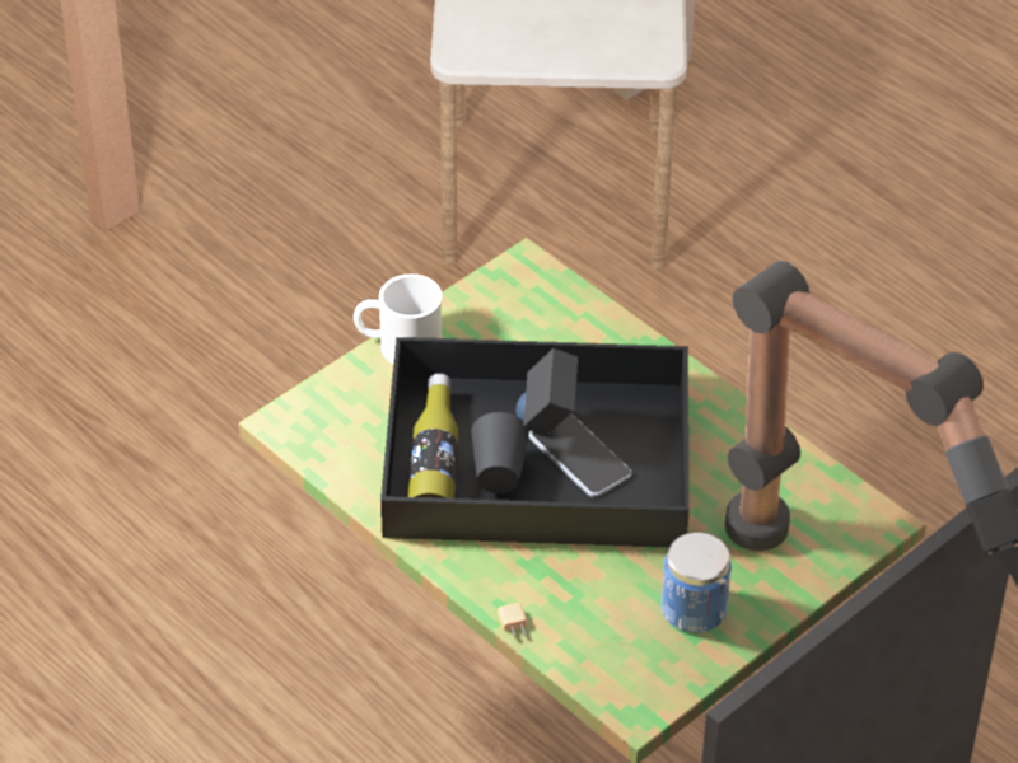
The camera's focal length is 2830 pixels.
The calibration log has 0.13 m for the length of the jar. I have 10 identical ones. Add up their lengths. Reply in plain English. That comes to 1.3 m.
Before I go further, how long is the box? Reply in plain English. 0.11 m.
